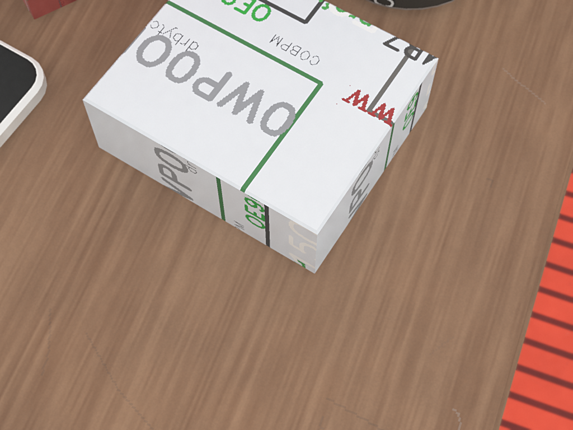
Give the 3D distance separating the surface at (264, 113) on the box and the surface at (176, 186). 4 cm
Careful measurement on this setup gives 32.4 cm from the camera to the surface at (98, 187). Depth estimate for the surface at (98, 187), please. 32.4 cm
